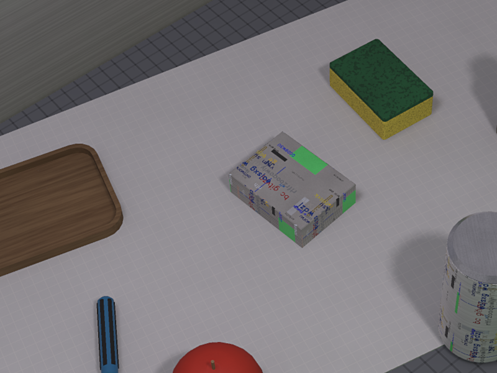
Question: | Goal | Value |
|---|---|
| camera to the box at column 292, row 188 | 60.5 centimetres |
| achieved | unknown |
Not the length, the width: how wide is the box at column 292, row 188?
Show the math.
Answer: Depth ≈ 107.2 cm
Endpoints: (251, 155), (334, 220)
Size in pixels = √((334 − 251)² + (220 − 155)²) = 105 px
Focal length ≈ 1200 px
Real size = depth × size in pixels / focal length = 107.2 × 105 / 1200 = 9.4 cm
